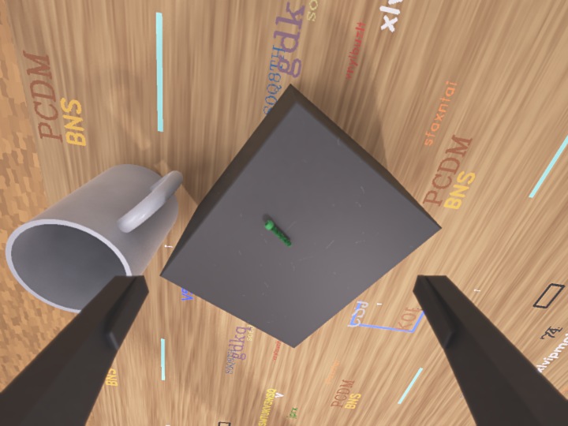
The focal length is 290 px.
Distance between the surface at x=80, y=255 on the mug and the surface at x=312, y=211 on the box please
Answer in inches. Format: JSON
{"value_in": 7.4}
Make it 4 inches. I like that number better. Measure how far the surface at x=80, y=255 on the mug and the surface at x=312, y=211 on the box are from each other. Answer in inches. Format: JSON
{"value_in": 7.4}
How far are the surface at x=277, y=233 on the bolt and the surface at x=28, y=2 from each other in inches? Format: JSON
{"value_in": 8.8}
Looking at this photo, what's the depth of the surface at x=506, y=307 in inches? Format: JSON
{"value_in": 12.9}
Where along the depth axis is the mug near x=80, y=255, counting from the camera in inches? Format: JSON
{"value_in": 8.9}
